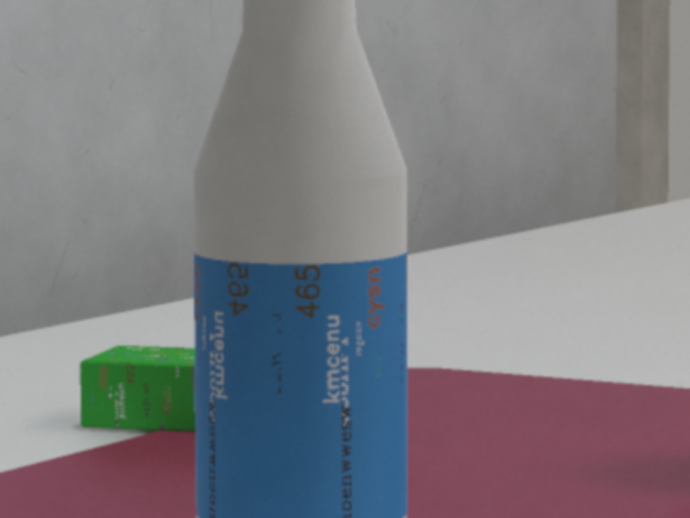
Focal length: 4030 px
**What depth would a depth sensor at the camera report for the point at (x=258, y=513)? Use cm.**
Approx. 111.8 centimeters

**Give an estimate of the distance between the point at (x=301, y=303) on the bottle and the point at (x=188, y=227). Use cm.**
Approx. 93.9 centimeters

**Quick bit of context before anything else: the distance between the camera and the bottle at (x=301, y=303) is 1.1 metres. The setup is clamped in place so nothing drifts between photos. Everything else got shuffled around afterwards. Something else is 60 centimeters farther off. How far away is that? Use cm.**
170 centimeters

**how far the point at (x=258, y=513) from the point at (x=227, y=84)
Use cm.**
Approx. 11.9 centimeters

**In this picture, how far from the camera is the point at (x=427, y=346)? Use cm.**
Approx. 174.5 centimeters

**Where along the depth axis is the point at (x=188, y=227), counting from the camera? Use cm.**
Approx. 202.9 centimeters

